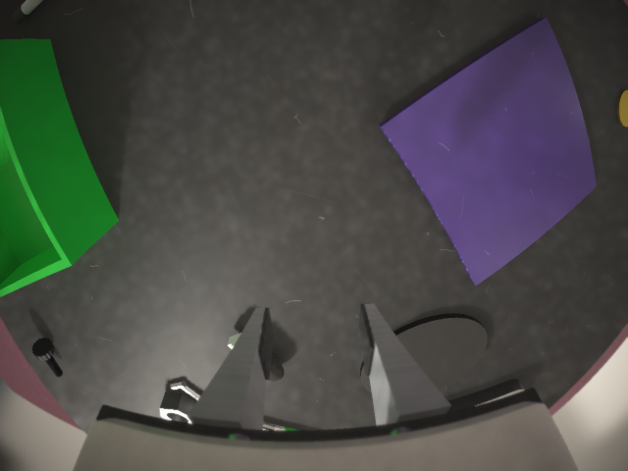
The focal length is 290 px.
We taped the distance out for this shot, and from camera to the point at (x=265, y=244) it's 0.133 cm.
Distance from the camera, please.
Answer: 0.133 cm can't be right. It looks like about 0.133 metres.
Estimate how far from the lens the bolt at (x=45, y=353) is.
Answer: 0.162 metres, roughly.
